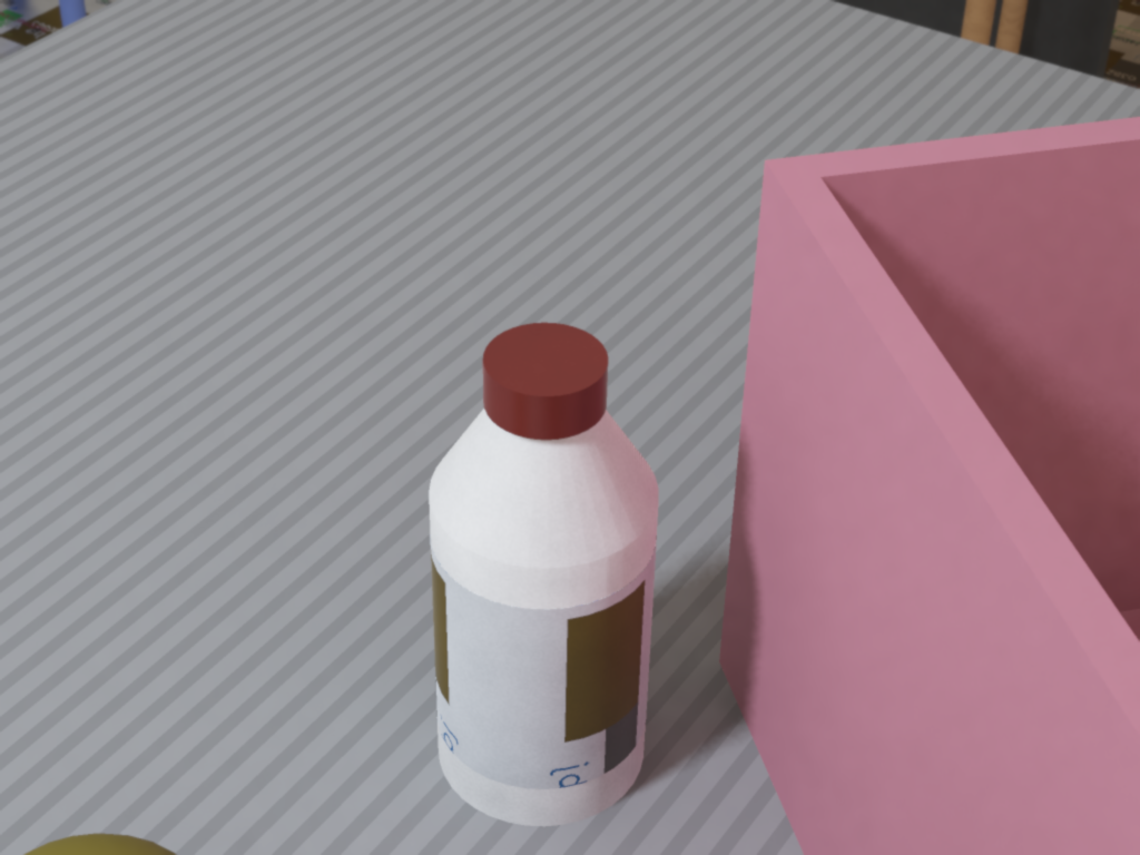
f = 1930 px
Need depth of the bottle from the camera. Estimated at 466 mm.
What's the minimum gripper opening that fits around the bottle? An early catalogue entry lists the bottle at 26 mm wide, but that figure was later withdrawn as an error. I'd say 56 mm.
